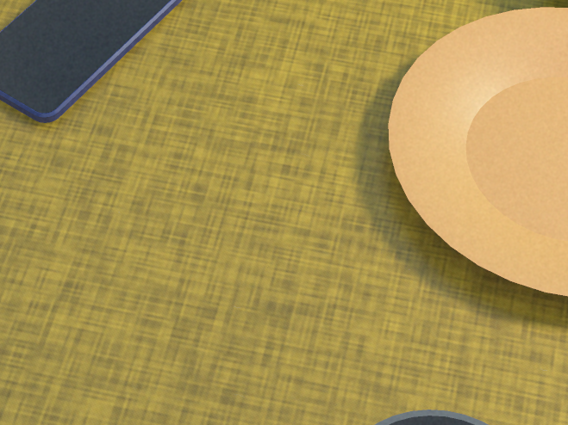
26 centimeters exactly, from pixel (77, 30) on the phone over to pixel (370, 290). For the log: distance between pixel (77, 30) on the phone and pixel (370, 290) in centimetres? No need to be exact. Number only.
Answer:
26
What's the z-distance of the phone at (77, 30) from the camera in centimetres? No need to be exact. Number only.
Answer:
93
